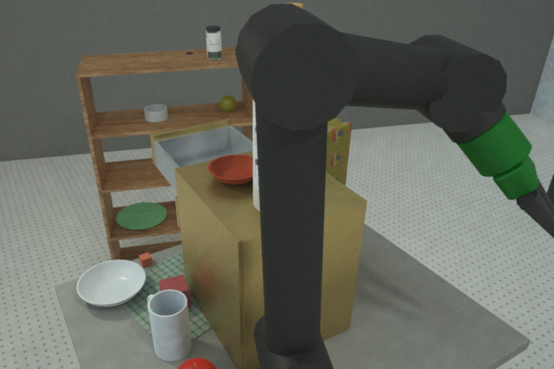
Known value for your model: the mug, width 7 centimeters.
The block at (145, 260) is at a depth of 116 centimeters.
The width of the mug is 7 centimeters.
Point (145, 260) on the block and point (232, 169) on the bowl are 38 centimeters apart.
